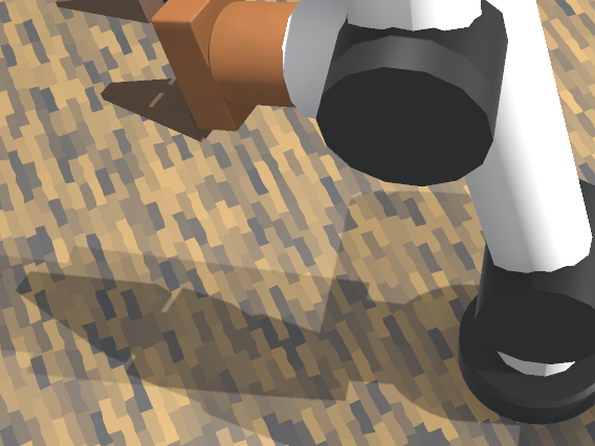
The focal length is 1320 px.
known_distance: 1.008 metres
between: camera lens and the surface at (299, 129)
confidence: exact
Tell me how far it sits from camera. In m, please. 1.008 metres.
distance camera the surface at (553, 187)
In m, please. 0.696 metres.
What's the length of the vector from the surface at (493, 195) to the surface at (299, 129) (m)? 0.331 metres.
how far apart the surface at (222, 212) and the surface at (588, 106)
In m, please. 0.291 metres.
